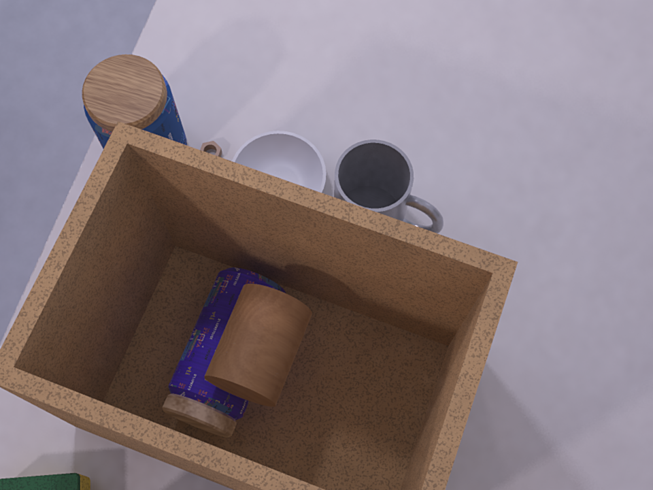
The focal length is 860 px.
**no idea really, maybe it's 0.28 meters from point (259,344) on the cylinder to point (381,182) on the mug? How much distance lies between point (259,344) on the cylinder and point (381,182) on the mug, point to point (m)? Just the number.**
0.236

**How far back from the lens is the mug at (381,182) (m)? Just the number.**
0.826

